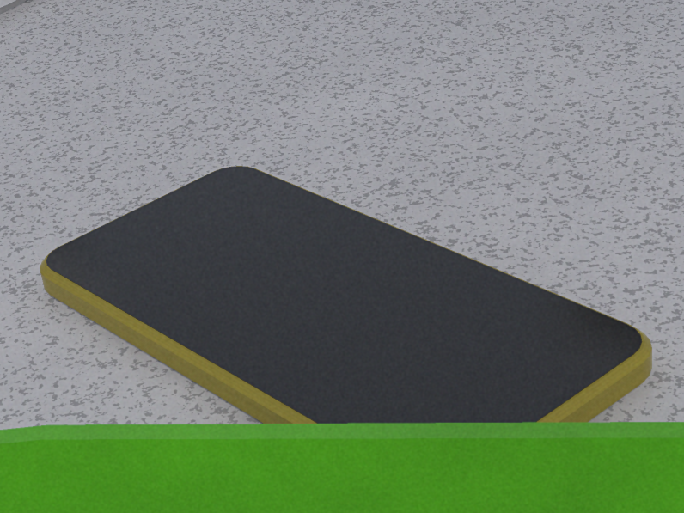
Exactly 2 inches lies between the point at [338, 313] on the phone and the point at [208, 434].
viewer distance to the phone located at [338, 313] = 9.8 inches.
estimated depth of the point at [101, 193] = 12.2 inches.
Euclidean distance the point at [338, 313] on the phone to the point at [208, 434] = 2 inches.
